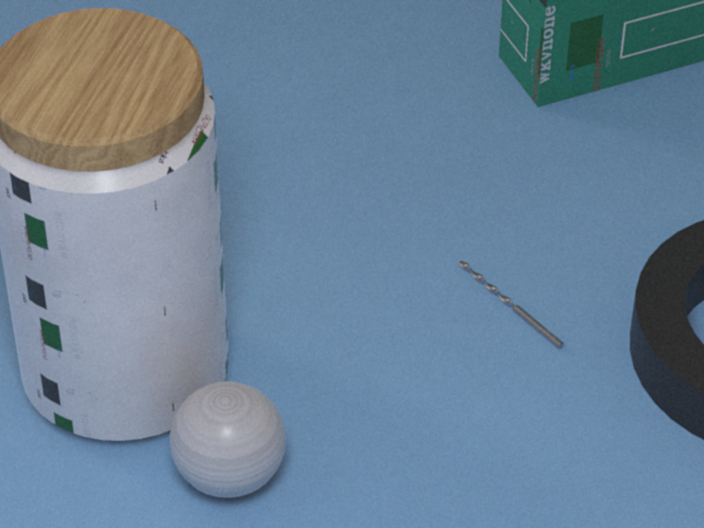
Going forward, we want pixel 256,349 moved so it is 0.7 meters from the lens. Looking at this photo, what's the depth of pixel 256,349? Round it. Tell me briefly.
0.82 meters or so.
